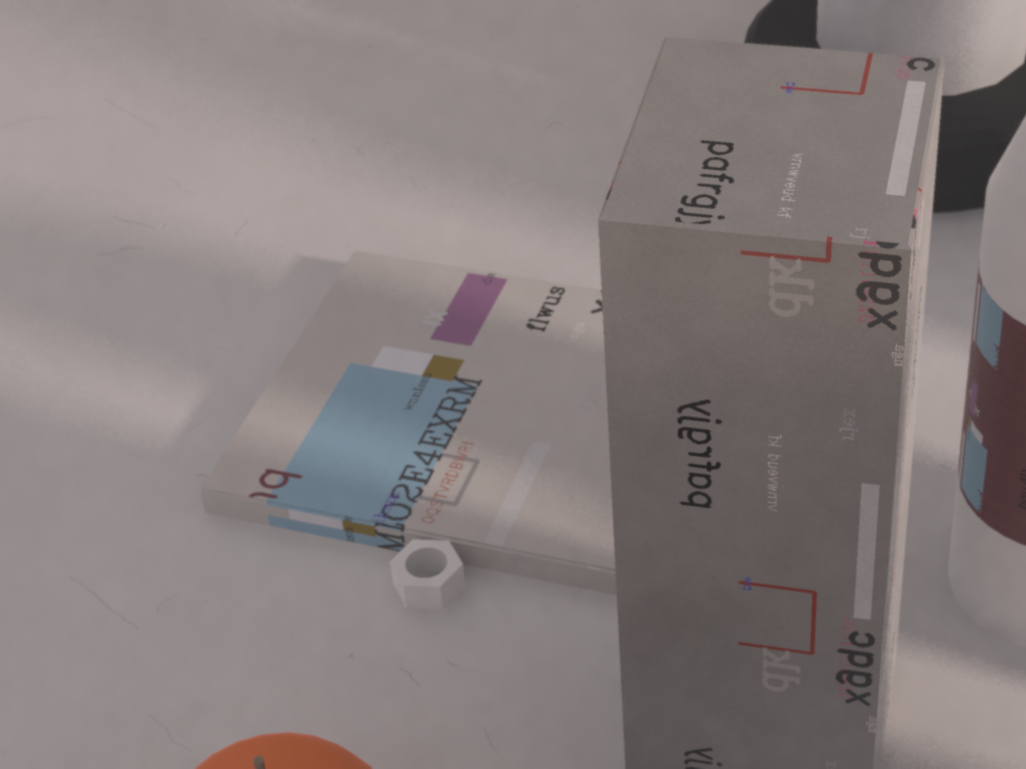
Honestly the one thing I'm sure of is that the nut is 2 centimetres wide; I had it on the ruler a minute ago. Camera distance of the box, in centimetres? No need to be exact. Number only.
42

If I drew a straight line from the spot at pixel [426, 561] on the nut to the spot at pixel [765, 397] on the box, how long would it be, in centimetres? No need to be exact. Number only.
20

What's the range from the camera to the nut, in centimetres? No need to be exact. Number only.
59

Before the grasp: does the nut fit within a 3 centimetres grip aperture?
yep

